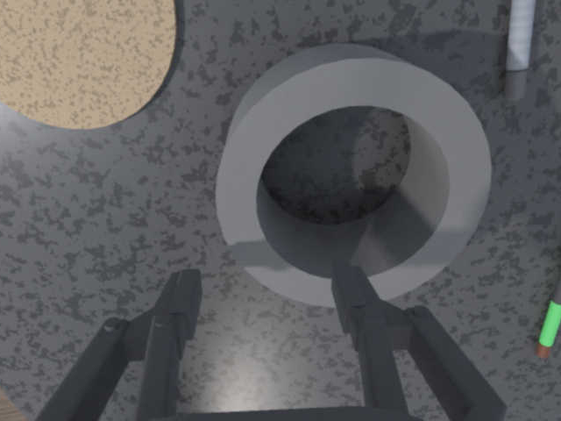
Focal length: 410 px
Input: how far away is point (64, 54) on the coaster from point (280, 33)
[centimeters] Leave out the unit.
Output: 9
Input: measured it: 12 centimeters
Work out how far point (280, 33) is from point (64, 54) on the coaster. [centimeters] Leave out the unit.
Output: 12
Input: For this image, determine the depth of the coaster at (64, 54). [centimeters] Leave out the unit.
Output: 22
